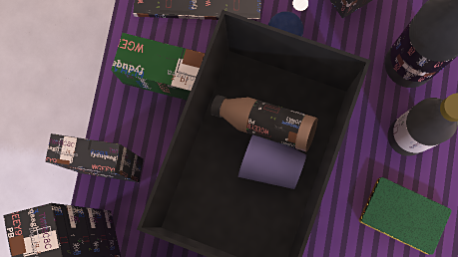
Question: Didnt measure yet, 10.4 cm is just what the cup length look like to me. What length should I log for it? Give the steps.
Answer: Distance from the camera ≈ 86.2 cm
Opposite edges: (244, 155), (299, 173)
Size in the image = √((299 − 244)² + (173 − 155)²) = 58 px
Focal length ≈ 620 px
True size = distance from the camera × size in the image ÷ focal length = 86.2 × 58 ÷ 620 = 8.1 cm
